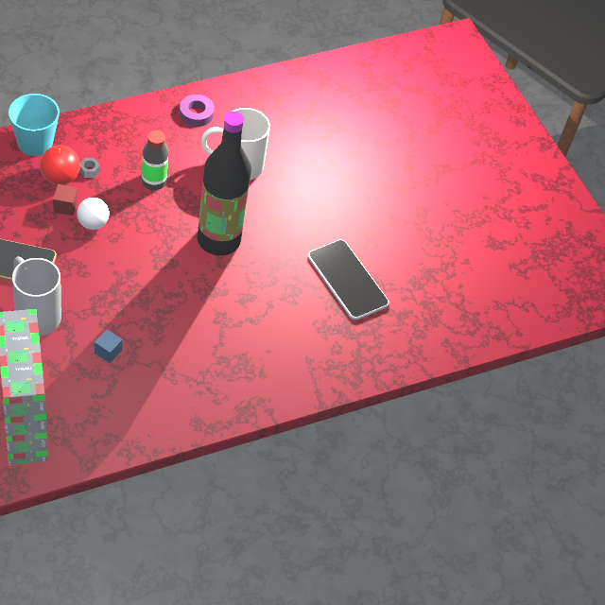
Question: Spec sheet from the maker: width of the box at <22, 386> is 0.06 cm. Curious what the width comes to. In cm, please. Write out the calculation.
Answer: 0.06 cm can't be right, so I'll go by the picture.
Distance from the camera ≈ 203.9 cm
Endpoints: (1, 388), (44, 385)
Size in pixels = √((44 − 1)² + (388 − 385)²) = 43 px
Focal length ≈ 1430 px
Real size = distance from the camera × size in pixels ÷ focal length = 203.9 × 43 ÷ 1430 = 6.1 cm
